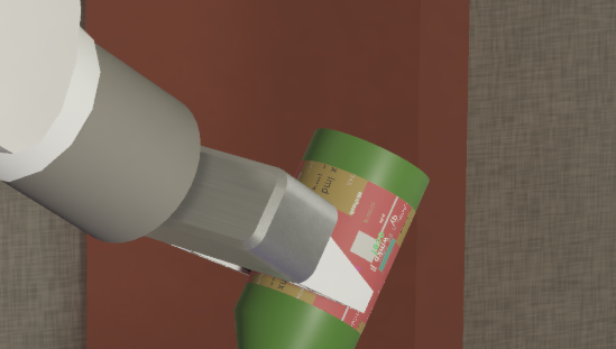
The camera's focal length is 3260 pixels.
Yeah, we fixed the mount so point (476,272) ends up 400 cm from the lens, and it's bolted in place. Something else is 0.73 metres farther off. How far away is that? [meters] 4.73 metres
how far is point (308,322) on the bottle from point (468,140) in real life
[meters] ~2.74 metres
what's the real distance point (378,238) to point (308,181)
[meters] ~0.03 metres
